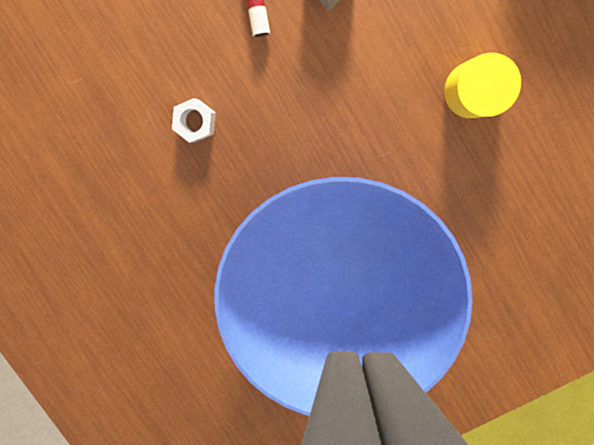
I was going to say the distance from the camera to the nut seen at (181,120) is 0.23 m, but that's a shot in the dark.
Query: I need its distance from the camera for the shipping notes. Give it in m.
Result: 0.393 m.
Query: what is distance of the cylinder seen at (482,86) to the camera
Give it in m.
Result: 0.343 m.
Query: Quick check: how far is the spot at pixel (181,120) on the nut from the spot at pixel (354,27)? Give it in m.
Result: 0.168 m.
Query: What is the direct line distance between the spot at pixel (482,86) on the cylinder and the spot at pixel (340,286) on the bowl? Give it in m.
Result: 0.207 m.
